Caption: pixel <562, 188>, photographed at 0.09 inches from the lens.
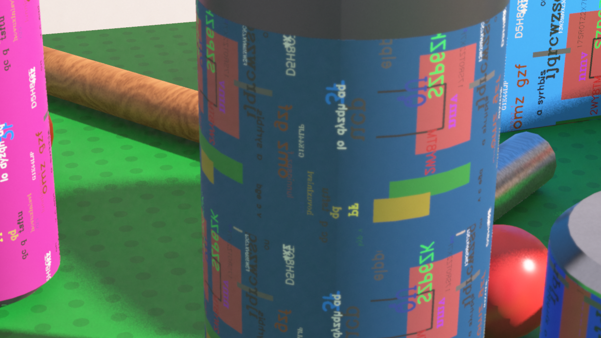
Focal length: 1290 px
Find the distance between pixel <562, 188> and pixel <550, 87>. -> Around 3 inches.
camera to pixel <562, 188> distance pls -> That 0.09 inches doesn't fit this picture. I'd estimate 23.8 inches.
